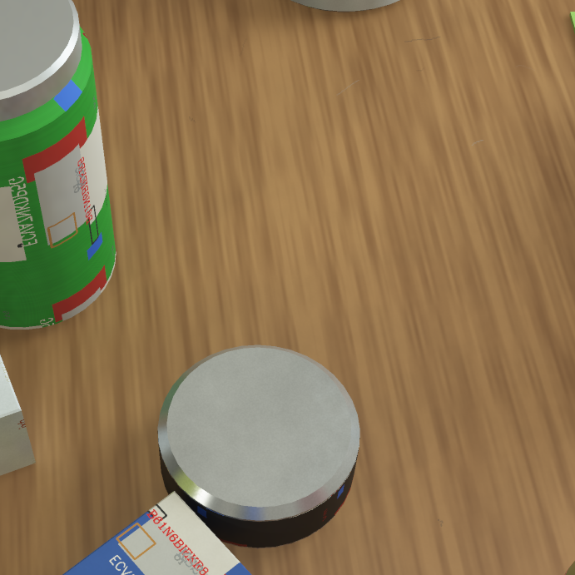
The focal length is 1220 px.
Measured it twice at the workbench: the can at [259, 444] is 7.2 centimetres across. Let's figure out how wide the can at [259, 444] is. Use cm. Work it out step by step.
True size ≈ 7.2 cm (from the question)
No estimate is needed, so the answer is 7.2 cm.
